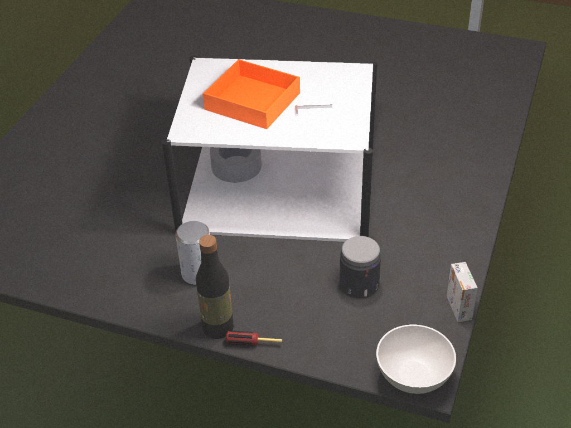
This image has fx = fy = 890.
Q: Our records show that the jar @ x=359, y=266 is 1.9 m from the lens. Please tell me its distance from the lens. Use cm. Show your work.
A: Depth ≈ 190.0 cm, as given
Answer: 190.0 cm
